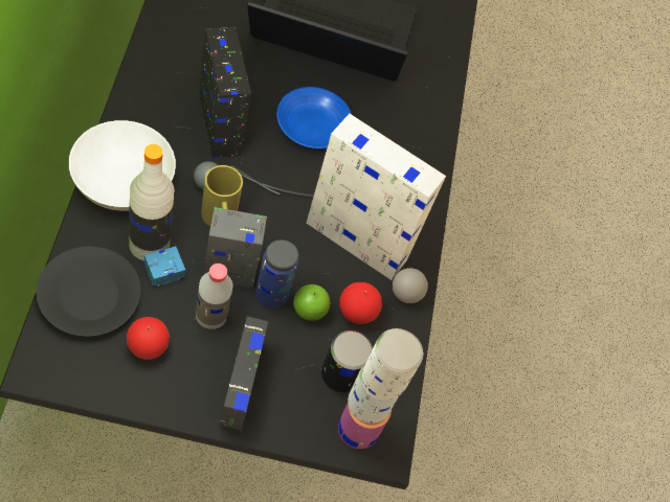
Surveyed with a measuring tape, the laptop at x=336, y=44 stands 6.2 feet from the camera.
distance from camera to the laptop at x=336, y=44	6.2 feet
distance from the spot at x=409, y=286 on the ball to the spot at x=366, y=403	1 foot
